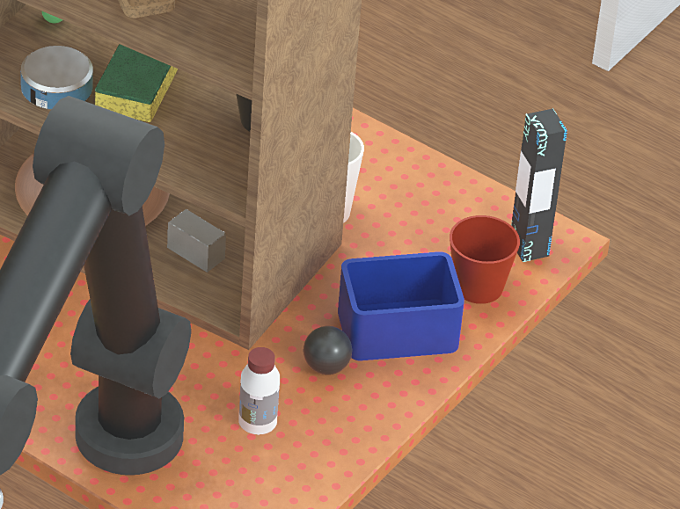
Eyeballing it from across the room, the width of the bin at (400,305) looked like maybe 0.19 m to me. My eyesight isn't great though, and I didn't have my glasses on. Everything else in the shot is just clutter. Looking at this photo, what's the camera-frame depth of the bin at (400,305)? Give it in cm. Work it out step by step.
Real size ≈ 14.8 cm
Edge pixels: (337, 311), (464, 301)
Size in the image = √((464 - 337)² + (311 - 301)²) = 127 px
Focal length ≈ 3060 px
Depth = focal length × real size / size in the image = 3060 × 14.8 / 127 = 356.6 cm
